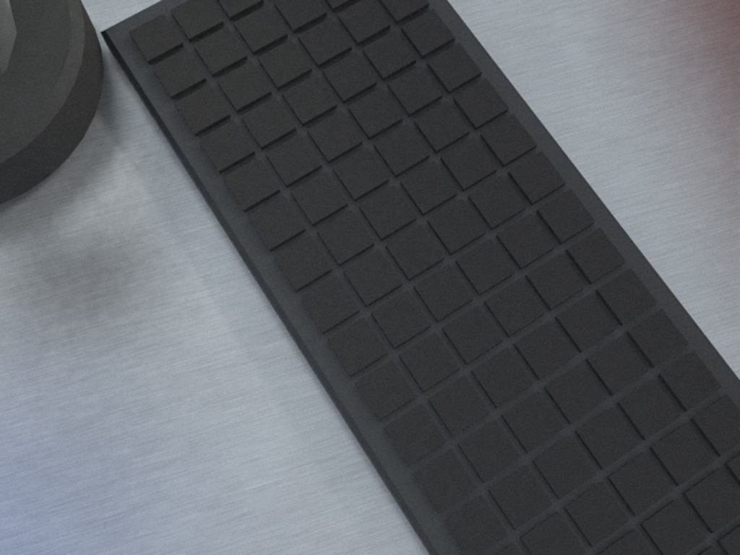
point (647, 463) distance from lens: 31 cm
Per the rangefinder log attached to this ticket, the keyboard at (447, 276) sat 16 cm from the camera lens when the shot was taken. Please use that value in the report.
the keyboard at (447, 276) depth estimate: 16 cm
